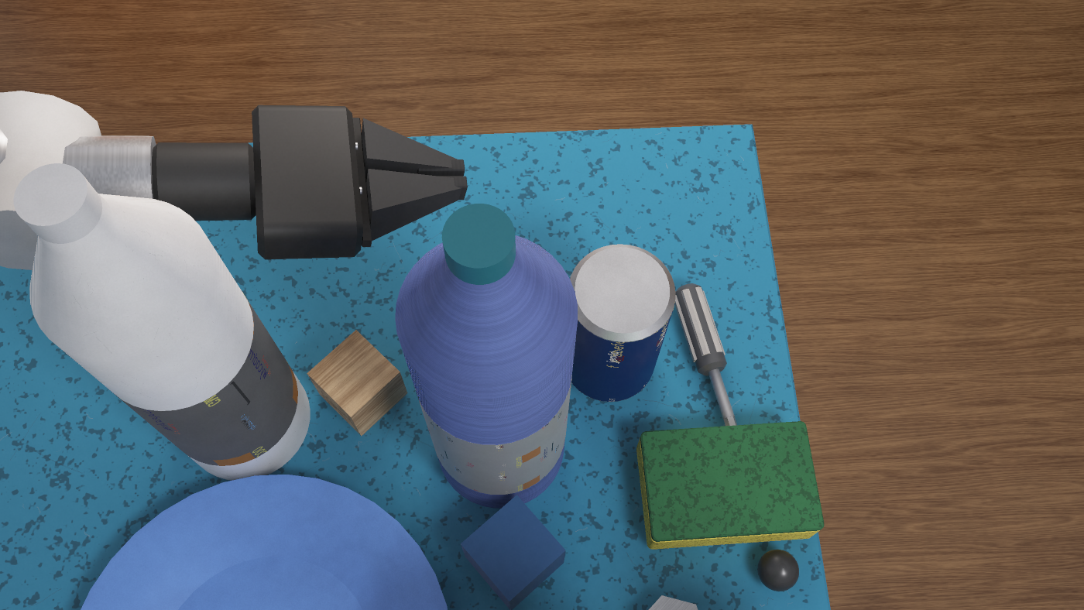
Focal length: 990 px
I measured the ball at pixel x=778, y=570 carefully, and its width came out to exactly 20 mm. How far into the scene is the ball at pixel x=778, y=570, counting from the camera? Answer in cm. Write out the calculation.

Actual size ≈ 2.0 cm (given)
Edges: (757, 570), (798, 570)
Apparent size = 798 − 757 = 41 px
Distance = focal length × actual size / apparent size = 990 × 2.0 / 41 = 48.3 cm
